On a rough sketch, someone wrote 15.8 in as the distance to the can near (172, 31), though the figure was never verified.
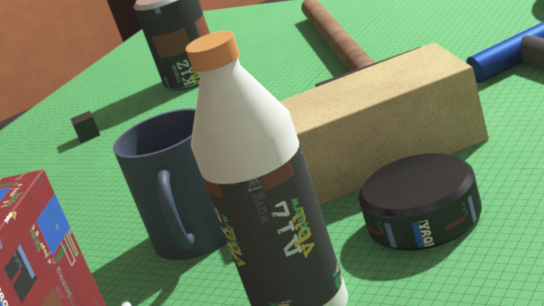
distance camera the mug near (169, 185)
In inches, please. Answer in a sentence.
Along the camera's viewing axis, the mug near (169, 185) is 27.6 in out.

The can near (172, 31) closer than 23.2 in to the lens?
Nope

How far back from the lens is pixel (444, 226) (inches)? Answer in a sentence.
Pixel (444, 226) has a depth from the camera of 25.8 in.

